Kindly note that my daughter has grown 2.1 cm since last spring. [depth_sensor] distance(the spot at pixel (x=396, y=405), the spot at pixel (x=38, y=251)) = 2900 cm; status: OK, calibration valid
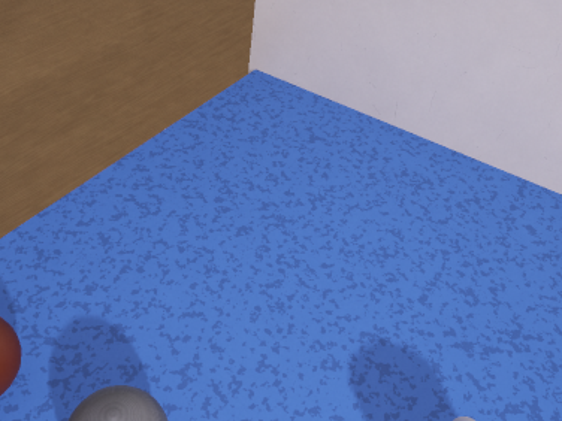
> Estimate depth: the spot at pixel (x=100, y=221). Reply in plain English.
Maybe 51.4 cm.
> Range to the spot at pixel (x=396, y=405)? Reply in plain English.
The camera is 41.3 cm from the spot at pixel (x=396, y=405).
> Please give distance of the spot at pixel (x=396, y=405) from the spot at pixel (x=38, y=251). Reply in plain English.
That 2900 cm doesn't fit this picture. I'd estimate 33.7 cm.
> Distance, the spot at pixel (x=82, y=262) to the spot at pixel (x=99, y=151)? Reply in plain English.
They're about 148.3 cm apart.
